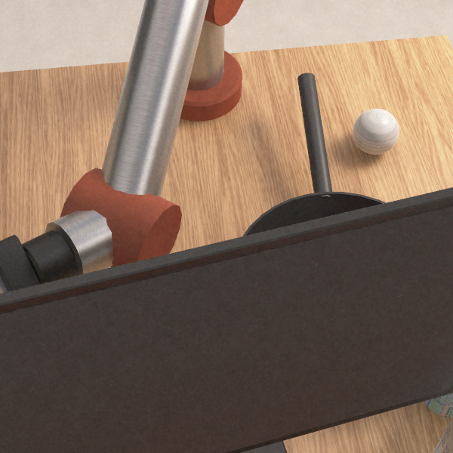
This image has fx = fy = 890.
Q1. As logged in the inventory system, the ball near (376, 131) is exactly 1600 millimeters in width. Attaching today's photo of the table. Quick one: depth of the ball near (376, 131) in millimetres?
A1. 1077 millimeters

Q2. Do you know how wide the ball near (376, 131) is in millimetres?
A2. About 55 millimeters, going by the photo. Is 1600 millimeters a typo?

